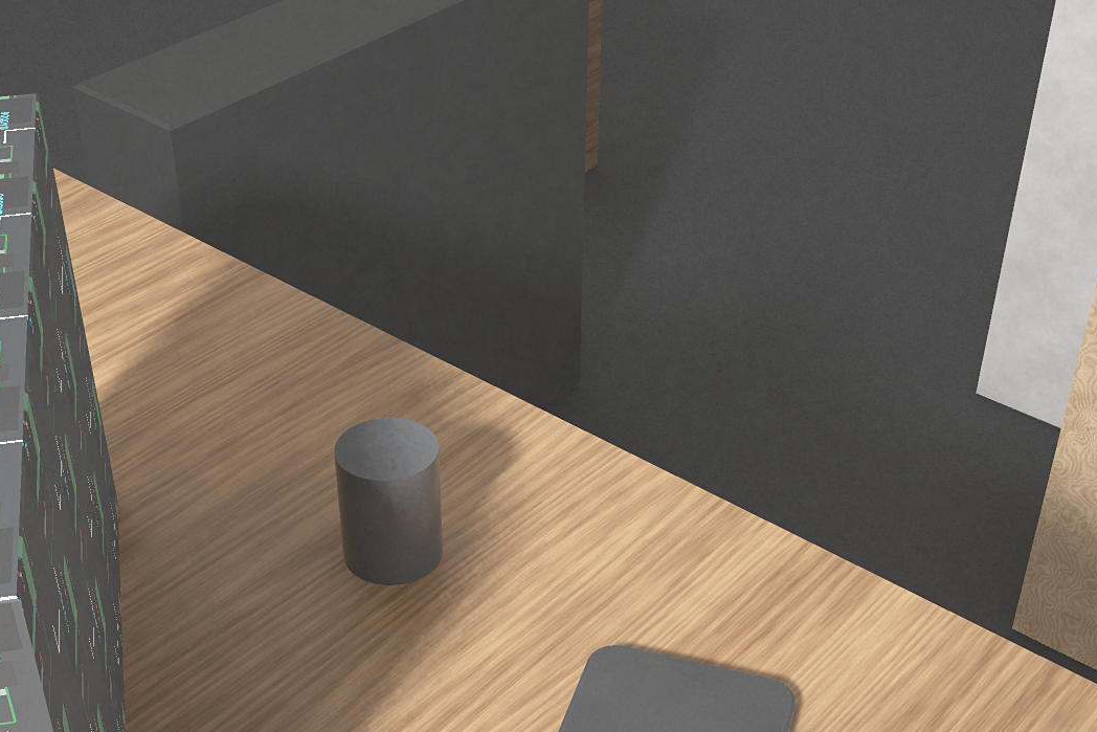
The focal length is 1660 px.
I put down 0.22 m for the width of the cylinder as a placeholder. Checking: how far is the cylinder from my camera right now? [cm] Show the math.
Actual size ≈ 3.9 cm
Opposite edges: (339, 505), (439, 497)
Apparent size = √((439 − 339)² + (505 − 497)²) = 100 px
Distance = focal length × actual size ÷ apparent size = 1660 × 3.9 ÷ 100 = 64.7 cm
